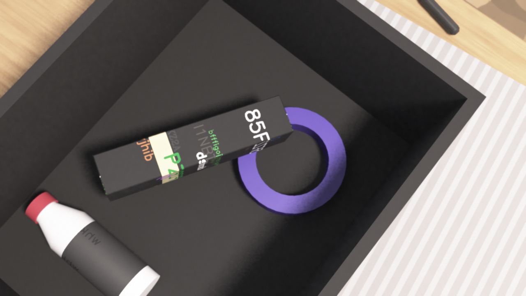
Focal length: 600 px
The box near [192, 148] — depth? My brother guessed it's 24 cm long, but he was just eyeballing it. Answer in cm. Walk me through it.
Actual span ~ 18.4 cm
Edge pixels: (101, 178), (287, 115)
Apparent span = sqrt((287 - 101)**2 + (178 - 115)**2) = 196 px
Depth = focal length * actual span / apparent span = 600 * 18.4 / 196 = 56.3 cm
